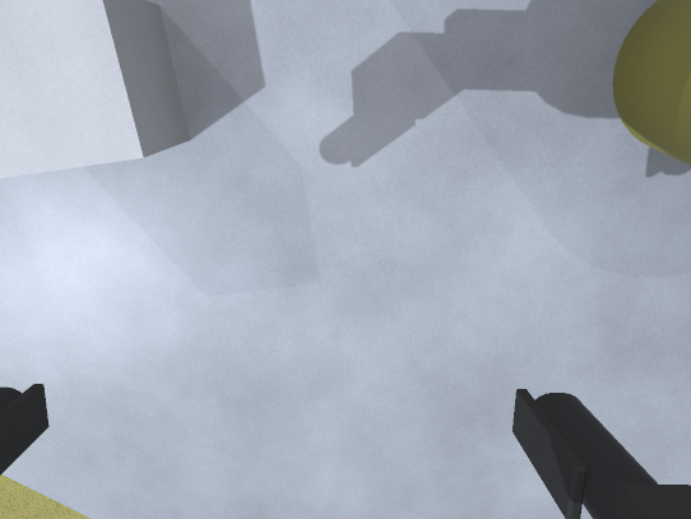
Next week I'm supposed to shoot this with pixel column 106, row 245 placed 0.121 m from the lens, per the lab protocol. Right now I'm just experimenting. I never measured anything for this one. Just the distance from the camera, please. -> Close to 0.188 m.
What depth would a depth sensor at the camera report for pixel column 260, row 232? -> 0.185 m or so.
